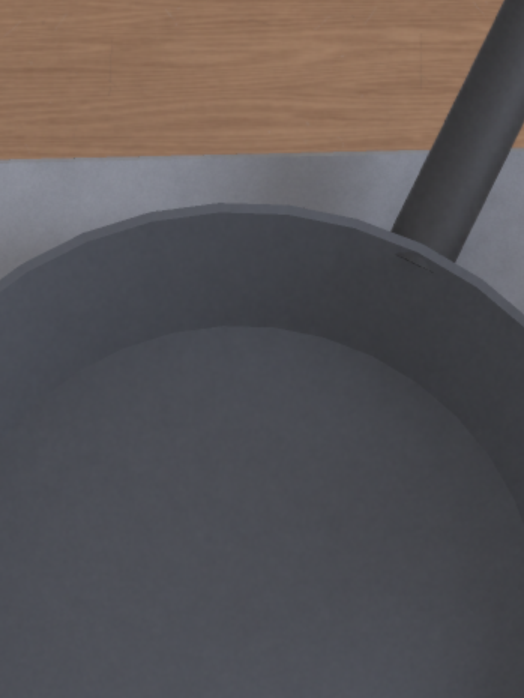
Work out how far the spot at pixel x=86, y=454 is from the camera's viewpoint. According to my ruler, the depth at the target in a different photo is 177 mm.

702 mm

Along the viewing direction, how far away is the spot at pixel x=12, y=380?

695 mm

